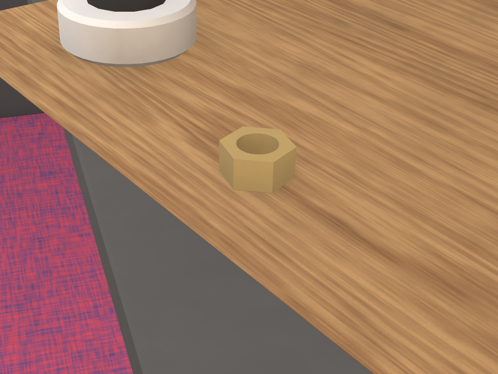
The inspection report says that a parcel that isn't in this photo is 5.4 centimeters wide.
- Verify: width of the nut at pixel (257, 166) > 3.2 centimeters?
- yes
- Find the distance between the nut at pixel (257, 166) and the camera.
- The nut at pixel (257, 166) sits about 47.8 centimeters away.
